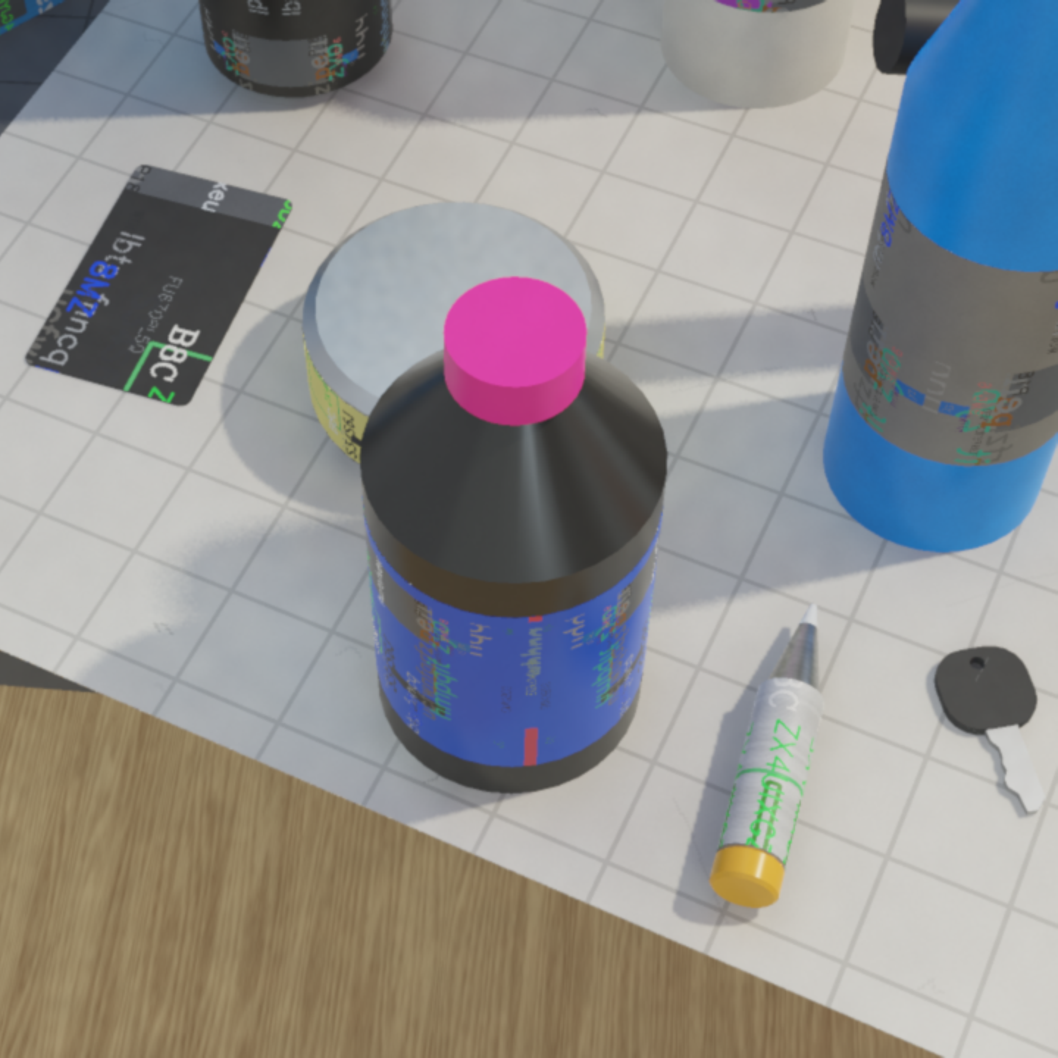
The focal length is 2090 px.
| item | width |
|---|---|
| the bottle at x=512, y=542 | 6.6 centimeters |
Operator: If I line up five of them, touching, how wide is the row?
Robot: 33 centimeters
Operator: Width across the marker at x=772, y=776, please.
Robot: Approximately 1.7 centimeters
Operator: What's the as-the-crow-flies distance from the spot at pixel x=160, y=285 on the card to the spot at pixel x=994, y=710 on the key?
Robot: Approximately 27.4 centimeters
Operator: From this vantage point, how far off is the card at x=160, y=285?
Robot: Approximately 64 centimeters
